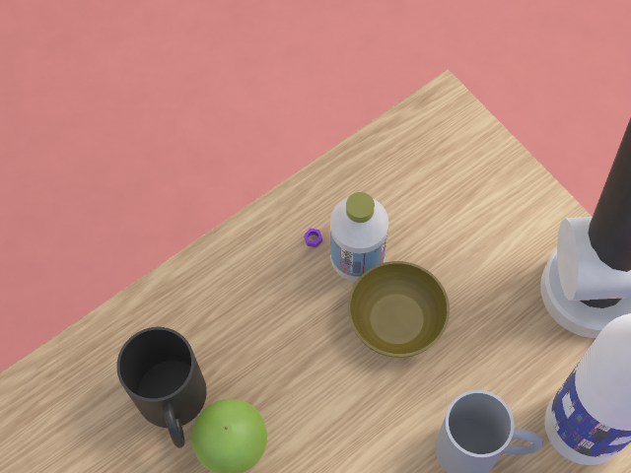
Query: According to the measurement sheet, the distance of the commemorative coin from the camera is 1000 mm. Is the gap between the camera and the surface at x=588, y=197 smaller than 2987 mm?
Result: Yes.
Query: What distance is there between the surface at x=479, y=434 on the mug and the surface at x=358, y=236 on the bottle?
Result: 252 mm.
